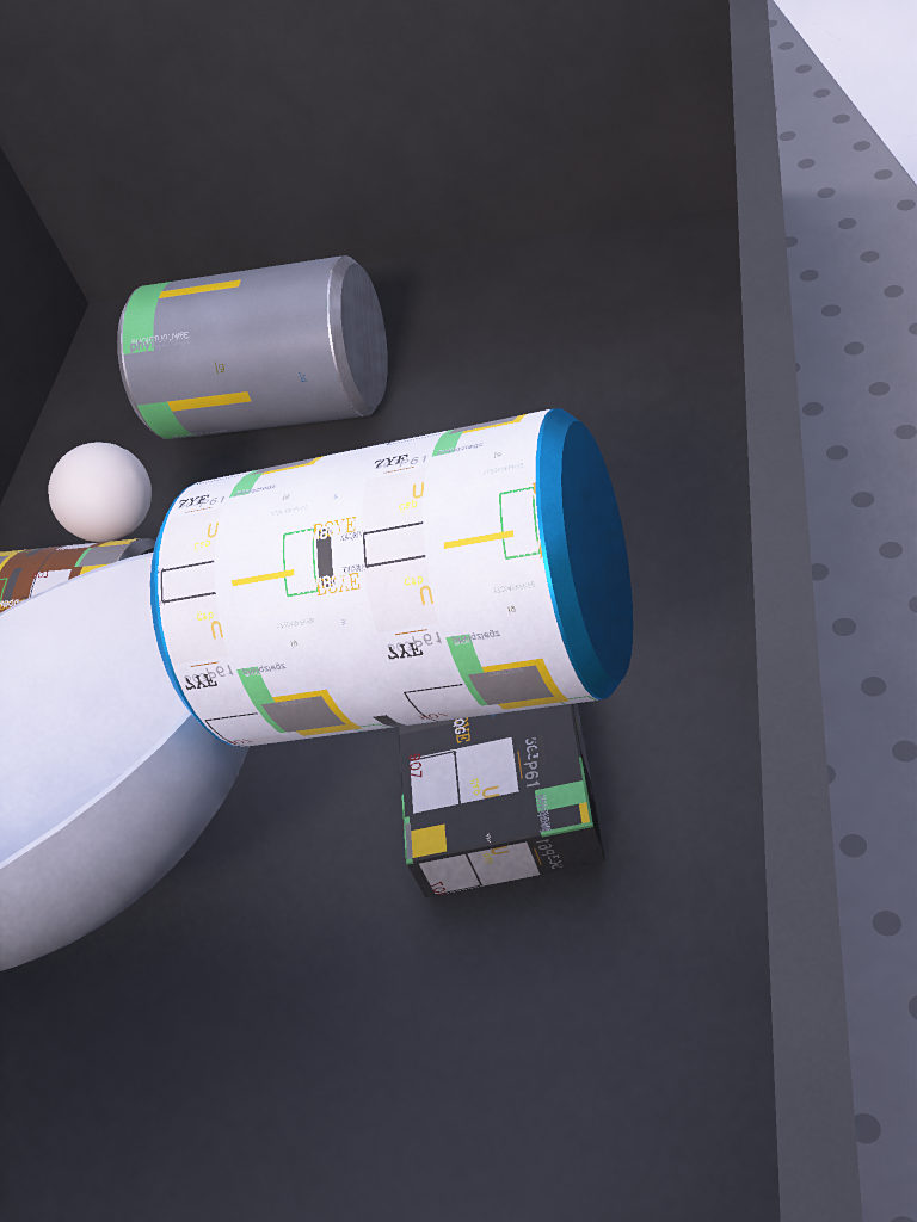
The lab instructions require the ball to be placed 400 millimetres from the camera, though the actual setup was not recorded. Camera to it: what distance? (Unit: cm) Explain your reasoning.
Physical size ≈ 3.9 cm
Endpoints: (49, 492), (151, 492)
Size in the image = 151 − 49 = 102 px
Focal length ≈ 1340 px
Distance from the camera = focal length × physical size / size in the image = 1340 × 3.9 / 102 = 51.2 cm
